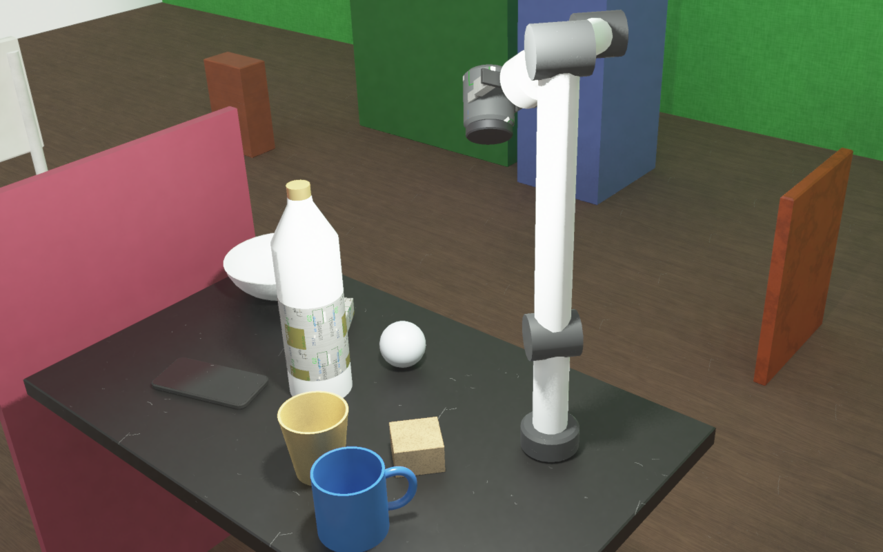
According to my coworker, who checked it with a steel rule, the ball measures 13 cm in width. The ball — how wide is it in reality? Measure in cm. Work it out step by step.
Real span = 13.0 cm (your figure)
Answer: 13.0 cm
